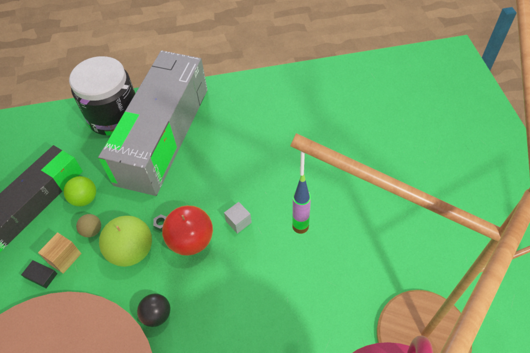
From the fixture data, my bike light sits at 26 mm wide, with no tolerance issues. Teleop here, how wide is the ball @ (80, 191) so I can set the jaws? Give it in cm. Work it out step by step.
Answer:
Distance from the camera: about 70.7 cm
Endpoints: (68, 202), (91, 180)
Size in the image = sqrt((91 - 68)^2 + (202 - 180)^2) = 32 px
Focal length: about 510 px
True size = distance from the camera * size in the image / focal length = 70.7 * 32 / 510 = 4.4 cm
